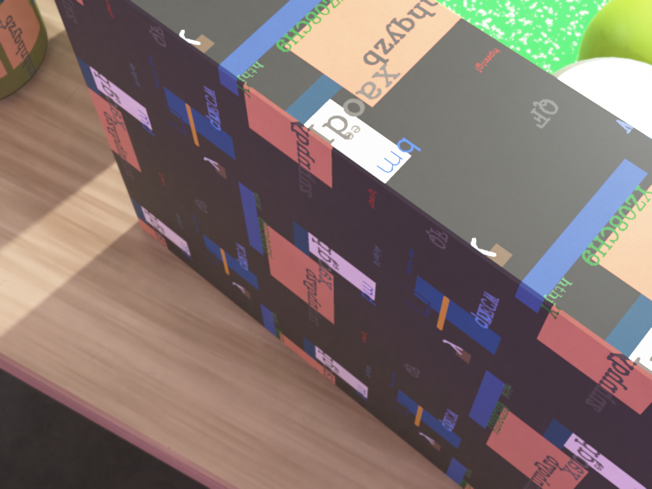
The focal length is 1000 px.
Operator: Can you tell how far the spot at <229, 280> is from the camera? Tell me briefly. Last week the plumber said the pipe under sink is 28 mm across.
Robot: Roughly 422 mm.
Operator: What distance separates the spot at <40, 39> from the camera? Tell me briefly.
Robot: Depth: 493 mm.
